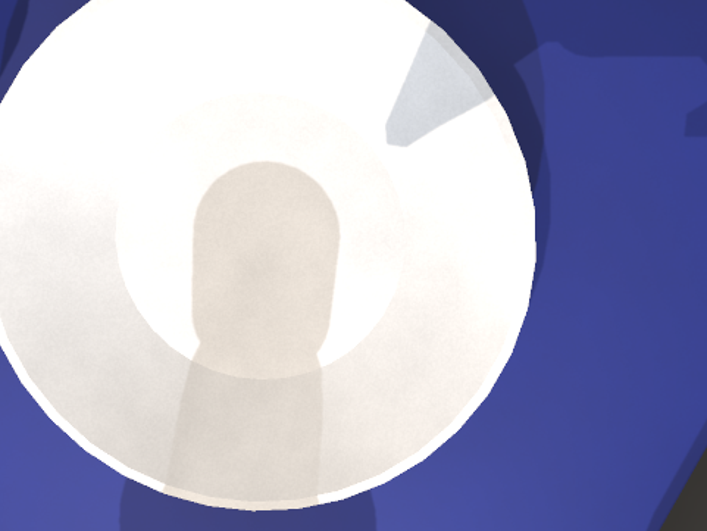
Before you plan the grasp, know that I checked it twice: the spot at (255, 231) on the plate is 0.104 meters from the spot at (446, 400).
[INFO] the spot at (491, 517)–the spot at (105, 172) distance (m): 0.227
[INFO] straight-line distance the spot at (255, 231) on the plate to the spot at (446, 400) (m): 0.104
